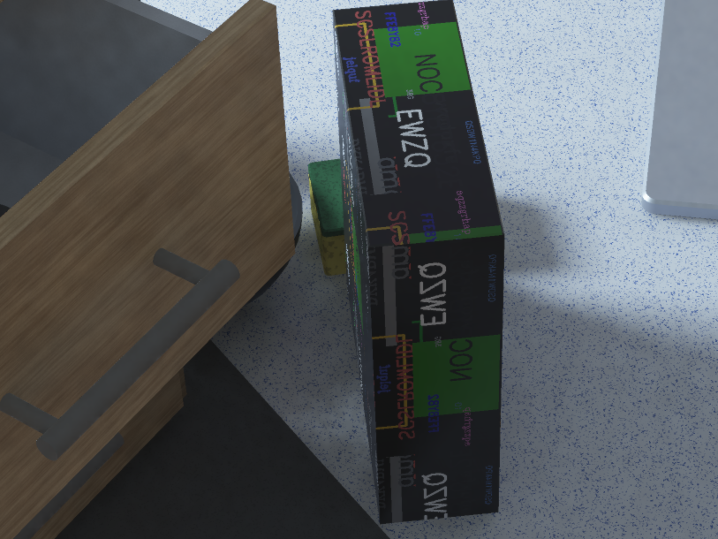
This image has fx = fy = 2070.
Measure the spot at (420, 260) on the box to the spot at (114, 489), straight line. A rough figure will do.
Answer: 25 cm
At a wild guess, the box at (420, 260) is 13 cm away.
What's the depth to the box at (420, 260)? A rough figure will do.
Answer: 95 cm
